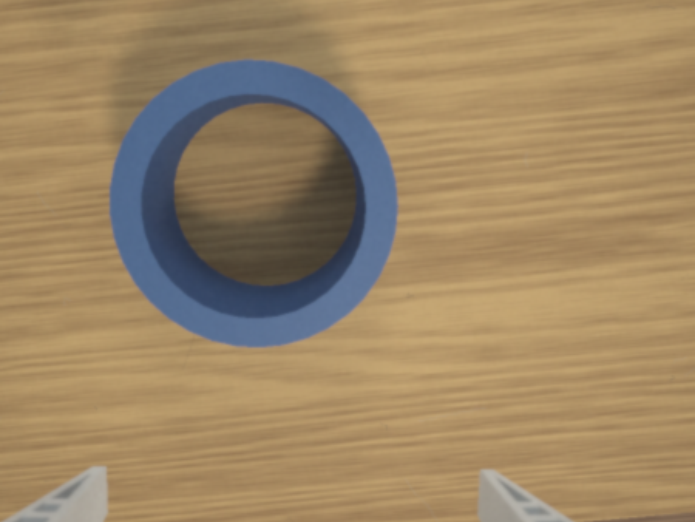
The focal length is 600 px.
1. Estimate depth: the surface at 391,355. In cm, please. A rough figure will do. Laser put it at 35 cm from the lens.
35
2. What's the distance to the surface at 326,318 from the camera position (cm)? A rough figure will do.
28
